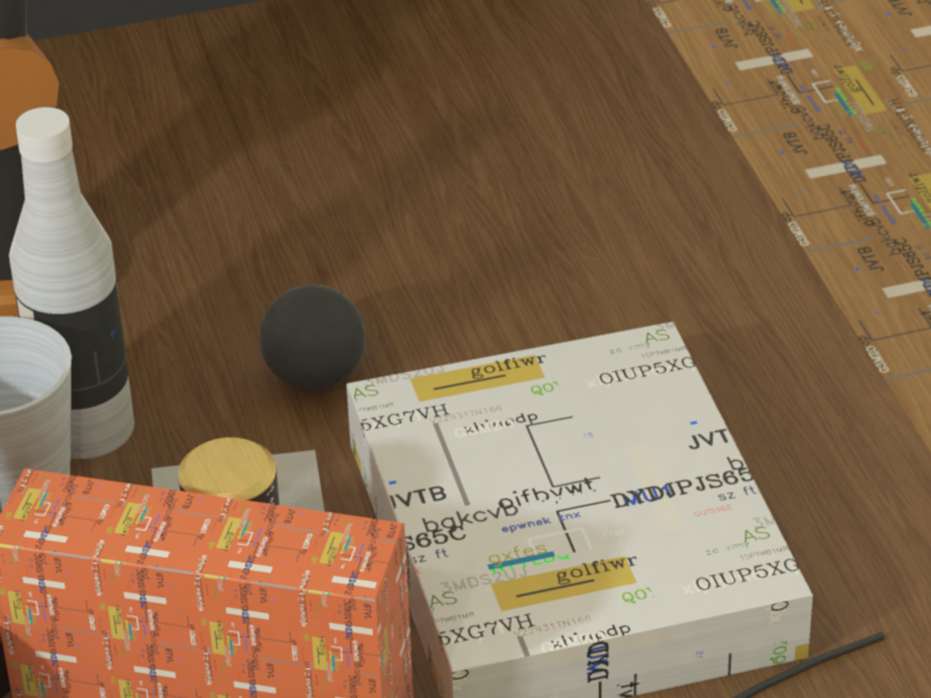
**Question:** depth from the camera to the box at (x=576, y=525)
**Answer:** approximately 1.67 m

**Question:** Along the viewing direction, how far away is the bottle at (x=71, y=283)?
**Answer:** approximately 1.7 m

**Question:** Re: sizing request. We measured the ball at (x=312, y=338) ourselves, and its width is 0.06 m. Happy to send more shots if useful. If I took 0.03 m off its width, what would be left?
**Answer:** 0.03 m

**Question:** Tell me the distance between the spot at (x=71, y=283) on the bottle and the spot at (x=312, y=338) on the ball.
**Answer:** approximately 0.15 m

